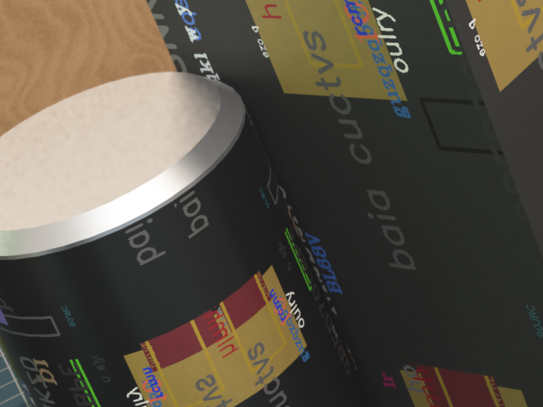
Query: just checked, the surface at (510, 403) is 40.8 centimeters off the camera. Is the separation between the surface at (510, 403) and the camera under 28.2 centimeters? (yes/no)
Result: no
